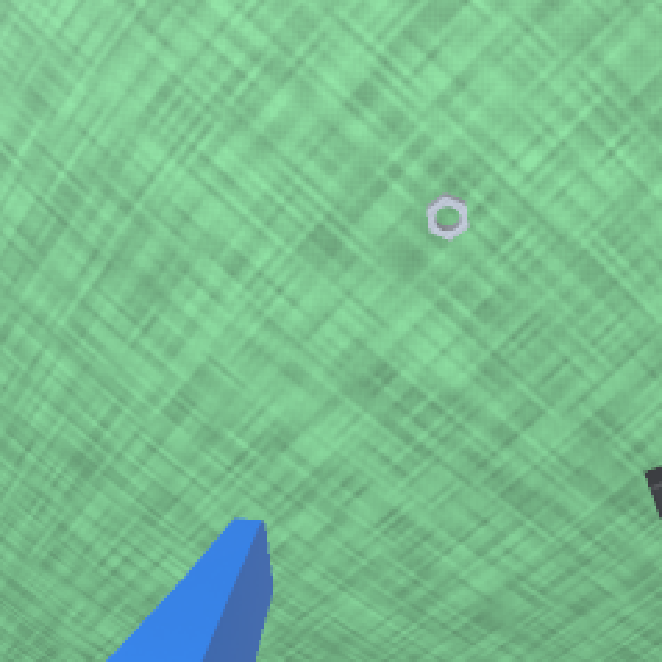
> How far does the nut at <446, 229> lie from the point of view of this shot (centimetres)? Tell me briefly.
Around 30 centimeters.
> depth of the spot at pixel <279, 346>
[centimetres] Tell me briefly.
It's 33.8 centimeters away.
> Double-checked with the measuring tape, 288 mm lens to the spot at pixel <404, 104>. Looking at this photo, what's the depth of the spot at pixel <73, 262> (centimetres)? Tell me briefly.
The depth is 33.7 centimeters.
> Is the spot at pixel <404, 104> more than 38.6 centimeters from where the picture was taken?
No
